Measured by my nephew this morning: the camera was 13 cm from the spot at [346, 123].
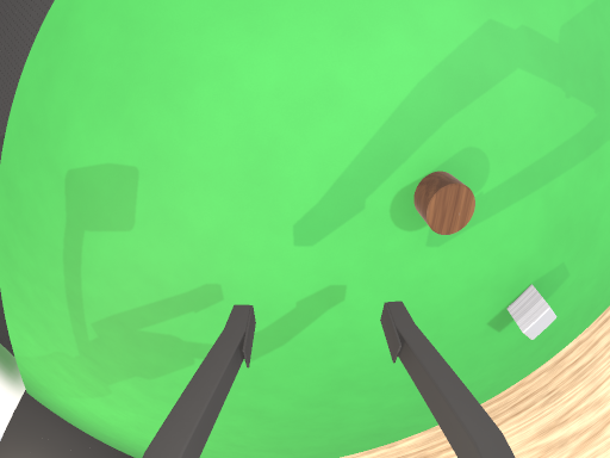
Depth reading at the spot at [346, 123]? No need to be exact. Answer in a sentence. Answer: No need to estimate: it's 13 cm.
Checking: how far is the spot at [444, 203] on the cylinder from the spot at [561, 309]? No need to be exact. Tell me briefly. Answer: 28 cm
